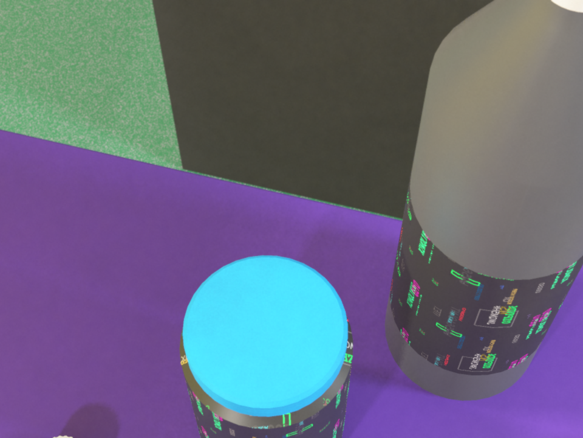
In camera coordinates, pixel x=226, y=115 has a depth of 48.9 inches.
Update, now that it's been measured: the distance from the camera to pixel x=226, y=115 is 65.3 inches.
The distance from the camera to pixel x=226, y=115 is 65.3 inches.
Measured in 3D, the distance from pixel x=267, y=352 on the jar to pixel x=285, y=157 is 44.4 inches.
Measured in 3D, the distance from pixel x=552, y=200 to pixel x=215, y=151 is 50.2 inches.
